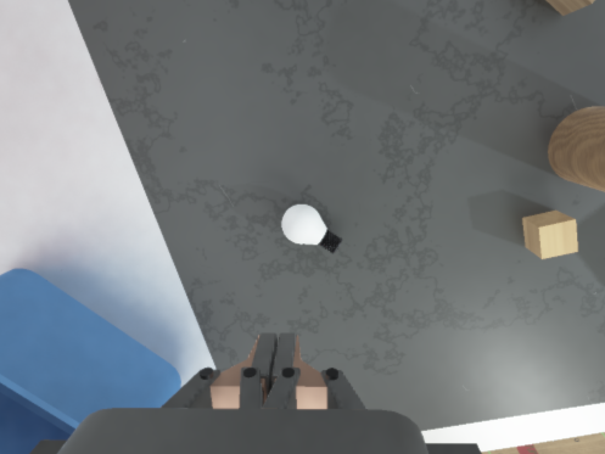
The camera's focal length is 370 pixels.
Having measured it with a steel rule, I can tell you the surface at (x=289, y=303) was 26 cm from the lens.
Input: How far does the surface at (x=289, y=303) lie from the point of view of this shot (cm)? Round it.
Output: 26 cm.
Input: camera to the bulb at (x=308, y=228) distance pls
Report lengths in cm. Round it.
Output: ~22 cm.
